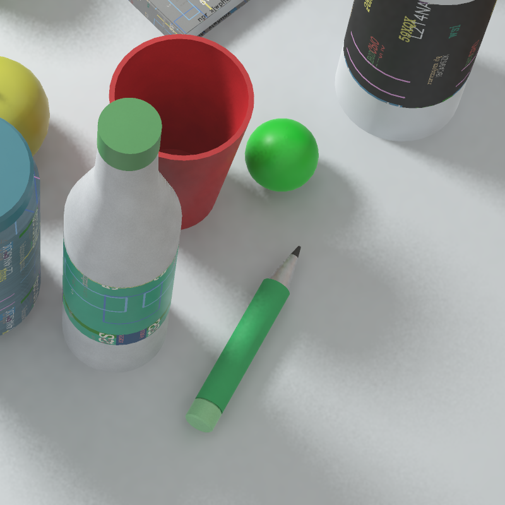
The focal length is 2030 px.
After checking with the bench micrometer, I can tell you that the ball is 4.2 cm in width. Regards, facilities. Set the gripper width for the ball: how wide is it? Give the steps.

Physical span = 4.2 cm (from the question)
So the width is 4.2 cm.
